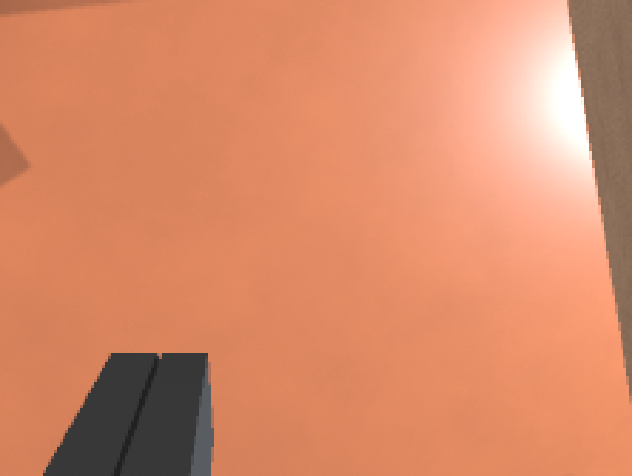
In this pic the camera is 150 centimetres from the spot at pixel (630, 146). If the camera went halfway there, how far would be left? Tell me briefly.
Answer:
That would be 75 centimetres.
